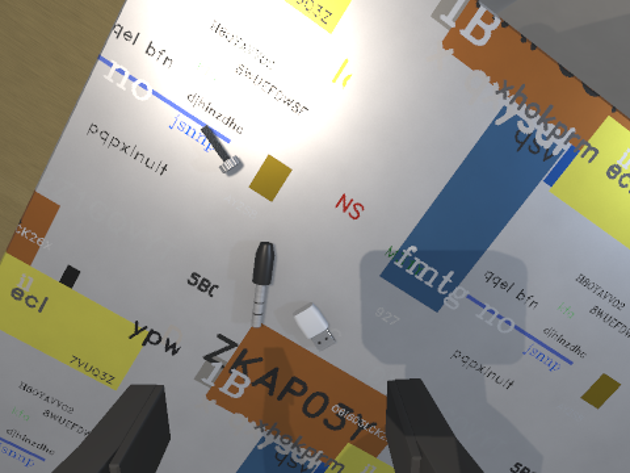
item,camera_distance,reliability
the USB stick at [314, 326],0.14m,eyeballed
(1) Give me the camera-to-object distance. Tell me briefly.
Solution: 0.245m or so.
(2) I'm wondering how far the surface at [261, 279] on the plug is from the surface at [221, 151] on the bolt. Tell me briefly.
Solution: 0.077m
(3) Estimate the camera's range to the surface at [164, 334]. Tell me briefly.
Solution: Estimated at 0.256m.
